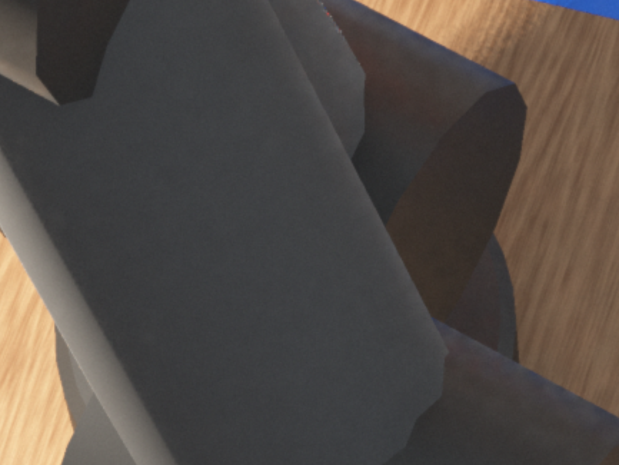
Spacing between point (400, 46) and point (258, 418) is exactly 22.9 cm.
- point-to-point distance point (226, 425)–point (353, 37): 22.8 cm
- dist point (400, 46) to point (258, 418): 22.9 cm
